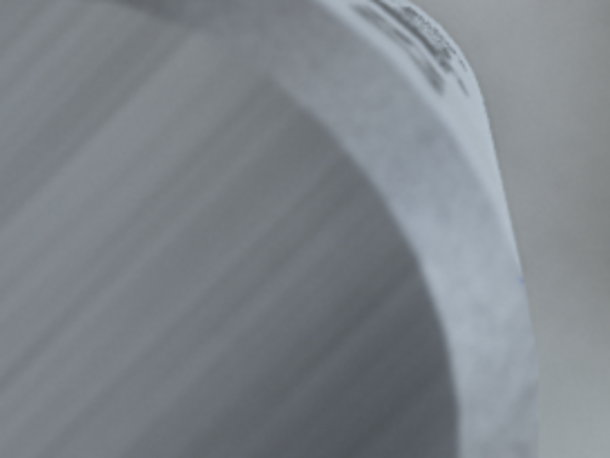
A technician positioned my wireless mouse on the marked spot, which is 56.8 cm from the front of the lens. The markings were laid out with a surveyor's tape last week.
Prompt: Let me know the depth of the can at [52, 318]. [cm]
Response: The depth is 5.9 cm.

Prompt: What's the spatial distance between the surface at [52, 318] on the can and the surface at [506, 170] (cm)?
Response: Roughly 13.7 cm.

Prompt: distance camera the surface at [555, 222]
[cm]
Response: It's about 18.8 cm away.

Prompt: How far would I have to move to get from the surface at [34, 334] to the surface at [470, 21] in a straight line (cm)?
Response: Somewhere around 13.7 cm.

